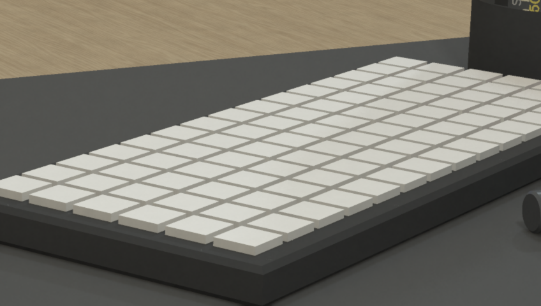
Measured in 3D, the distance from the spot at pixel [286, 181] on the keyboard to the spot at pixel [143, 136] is 78 mm.
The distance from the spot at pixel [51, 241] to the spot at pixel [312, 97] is 197 mm.
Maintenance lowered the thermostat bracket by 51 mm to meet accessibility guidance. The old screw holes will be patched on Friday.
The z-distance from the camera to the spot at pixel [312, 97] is 852 mm.
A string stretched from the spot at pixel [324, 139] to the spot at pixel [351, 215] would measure 95 mm.
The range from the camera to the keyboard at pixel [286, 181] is 726 mm.
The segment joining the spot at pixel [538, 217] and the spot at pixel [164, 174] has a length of 132 mm.
